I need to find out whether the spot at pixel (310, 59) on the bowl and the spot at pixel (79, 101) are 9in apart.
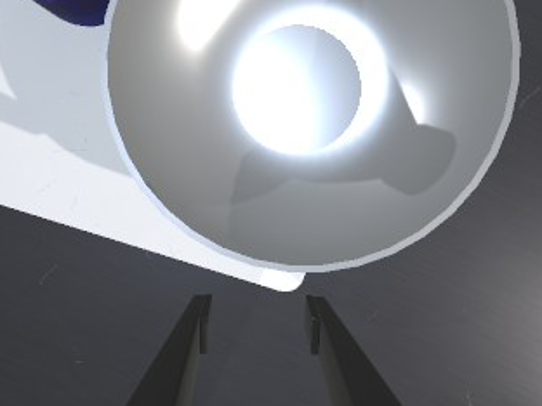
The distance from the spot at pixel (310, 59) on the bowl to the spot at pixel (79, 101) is 5in.
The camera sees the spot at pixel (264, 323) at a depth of 9in.
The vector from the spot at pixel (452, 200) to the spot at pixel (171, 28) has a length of 6in.
